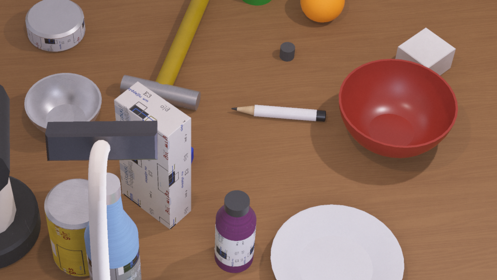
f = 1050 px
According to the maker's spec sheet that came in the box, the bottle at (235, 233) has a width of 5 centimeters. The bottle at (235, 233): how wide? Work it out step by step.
True span: about 5.0 cm, as given
No estimate is needed, so the answer is 5.0 cm.
